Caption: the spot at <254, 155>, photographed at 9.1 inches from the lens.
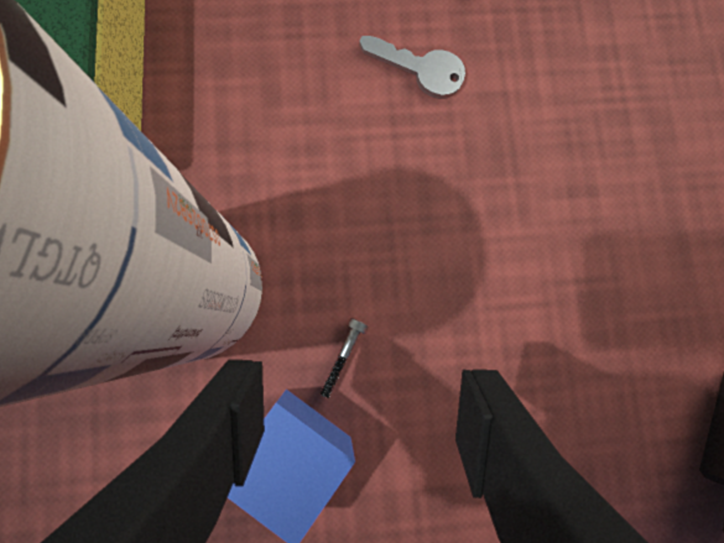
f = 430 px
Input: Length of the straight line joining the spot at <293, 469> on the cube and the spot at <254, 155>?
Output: It comes to 6.2 inches.
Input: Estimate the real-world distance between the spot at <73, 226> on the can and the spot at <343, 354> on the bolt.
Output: I get 6.5 inches.
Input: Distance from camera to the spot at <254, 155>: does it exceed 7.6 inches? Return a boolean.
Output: true
